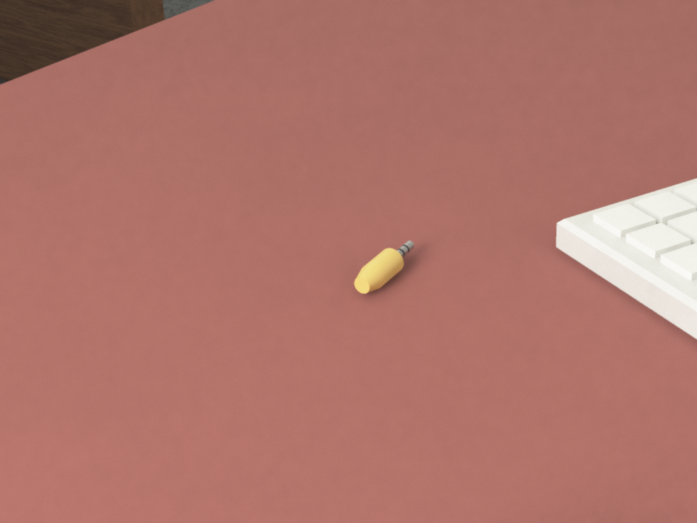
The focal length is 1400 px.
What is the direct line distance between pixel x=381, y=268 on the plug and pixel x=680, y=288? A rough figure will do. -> 11 centimeters
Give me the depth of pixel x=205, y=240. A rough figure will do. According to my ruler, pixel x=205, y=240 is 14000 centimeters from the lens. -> 14000 centimeters can't be right. It looks like about 55 centimeters.
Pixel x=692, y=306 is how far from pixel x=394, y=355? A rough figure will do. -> 10 centimeters
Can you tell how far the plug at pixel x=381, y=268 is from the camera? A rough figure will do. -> 50 centimeters
